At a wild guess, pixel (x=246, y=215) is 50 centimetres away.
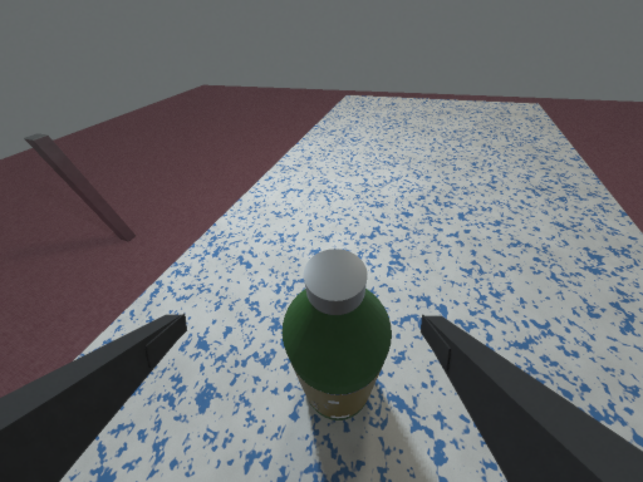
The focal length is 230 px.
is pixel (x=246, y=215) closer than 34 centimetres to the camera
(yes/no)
No.

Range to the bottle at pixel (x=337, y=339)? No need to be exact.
Approx. 12 centimetres.

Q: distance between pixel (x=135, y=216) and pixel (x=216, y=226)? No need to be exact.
Approx. 189 centimetres.

